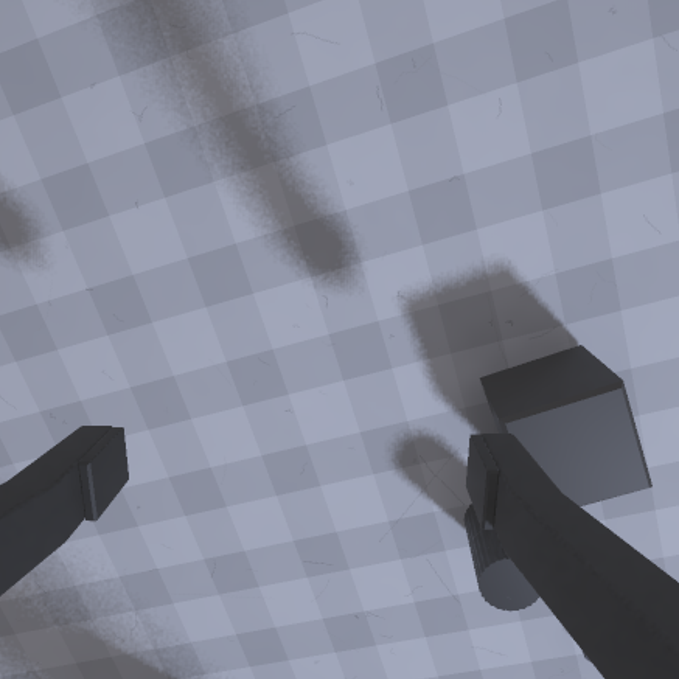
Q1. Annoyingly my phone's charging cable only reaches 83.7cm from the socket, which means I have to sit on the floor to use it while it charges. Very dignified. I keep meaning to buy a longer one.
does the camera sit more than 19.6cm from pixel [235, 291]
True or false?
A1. false

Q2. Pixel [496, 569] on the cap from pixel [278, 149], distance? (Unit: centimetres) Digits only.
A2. 12.8

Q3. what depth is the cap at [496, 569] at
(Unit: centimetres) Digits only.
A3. 14.1

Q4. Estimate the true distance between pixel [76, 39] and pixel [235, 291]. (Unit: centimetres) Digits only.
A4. 7.8

